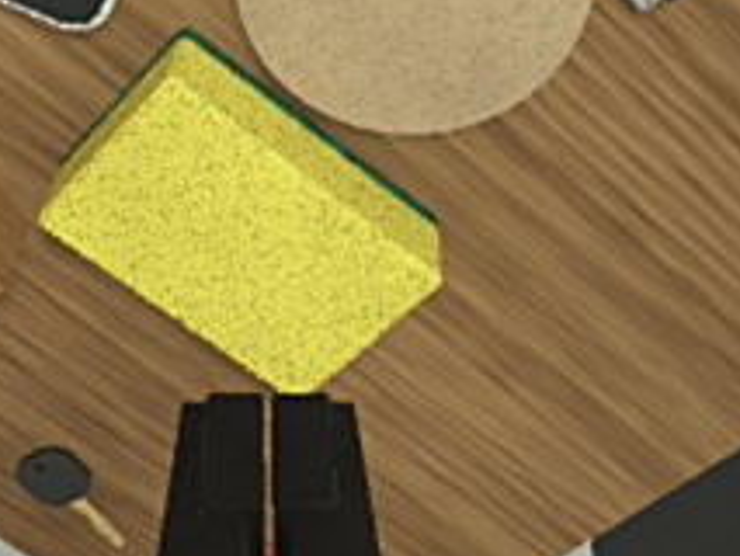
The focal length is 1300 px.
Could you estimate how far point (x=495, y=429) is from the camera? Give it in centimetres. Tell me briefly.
Somewhere near 44.7 cm.
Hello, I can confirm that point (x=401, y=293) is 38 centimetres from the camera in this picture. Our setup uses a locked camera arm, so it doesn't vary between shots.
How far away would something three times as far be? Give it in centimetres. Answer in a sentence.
Going by the figure you gave, it's 114 cm.
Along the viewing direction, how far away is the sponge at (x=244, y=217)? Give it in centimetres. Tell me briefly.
36.5 cm from the camera.
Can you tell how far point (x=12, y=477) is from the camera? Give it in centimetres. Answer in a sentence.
That's 47.8 cm.
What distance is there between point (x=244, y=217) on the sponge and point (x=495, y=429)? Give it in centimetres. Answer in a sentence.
I get 13.8 cm.
